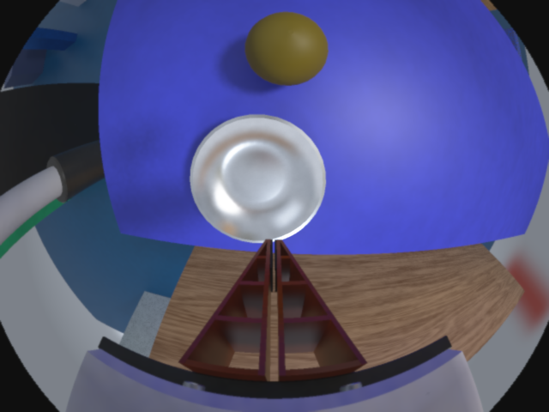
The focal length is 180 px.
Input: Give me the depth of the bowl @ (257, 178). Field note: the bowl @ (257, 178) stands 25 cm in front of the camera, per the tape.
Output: From what you told me, 25 cm.
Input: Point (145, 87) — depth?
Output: 18.3 cm from the camera.
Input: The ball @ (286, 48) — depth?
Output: The camera is 11.5 cm from the ball @ (286, 48).
